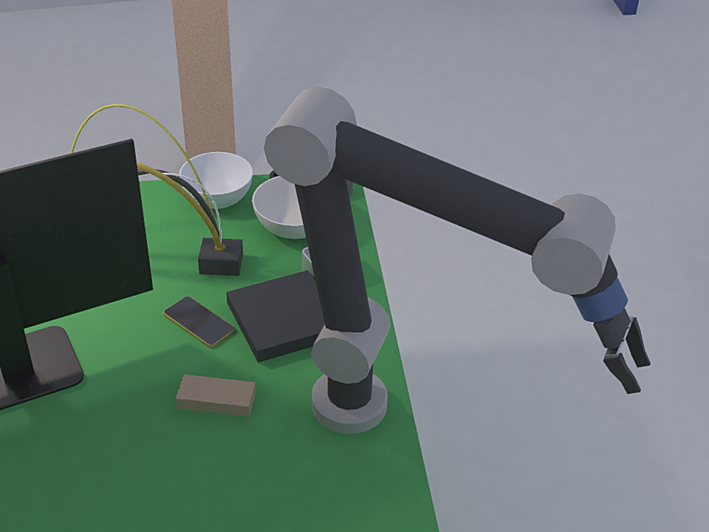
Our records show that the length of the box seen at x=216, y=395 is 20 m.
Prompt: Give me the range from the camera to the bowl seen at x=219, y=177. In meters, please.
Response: 2.47 m.

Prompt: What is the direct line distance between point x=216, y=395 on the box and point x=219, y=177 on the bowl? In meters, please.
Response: 0.69 m.

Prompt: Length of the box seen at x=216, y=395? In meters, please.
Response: About 0.14 m, going by the photo. Is 20 m a typo?

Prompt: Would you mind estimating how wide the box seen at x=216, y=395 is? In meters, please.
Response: 0.06 m.

